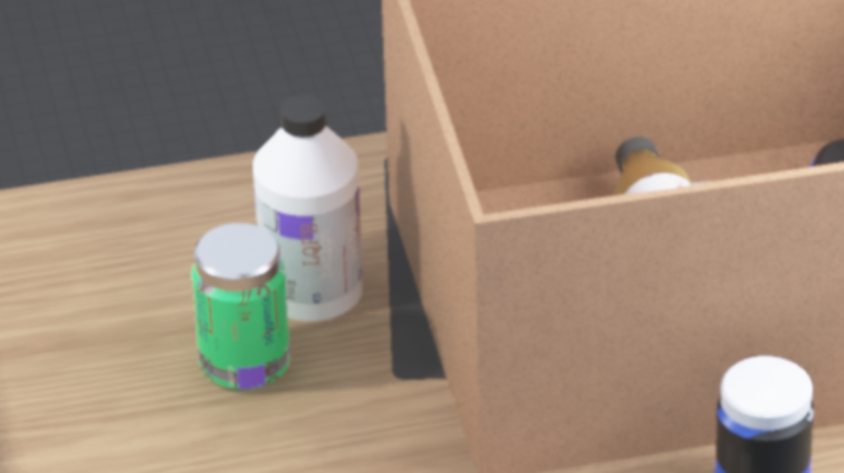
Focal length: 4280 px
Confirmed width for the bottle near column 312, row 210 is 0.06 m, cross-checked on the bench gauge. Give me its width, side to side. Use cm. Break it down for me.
True size = 6.0 cm, as given
Answer: 6.0 cm
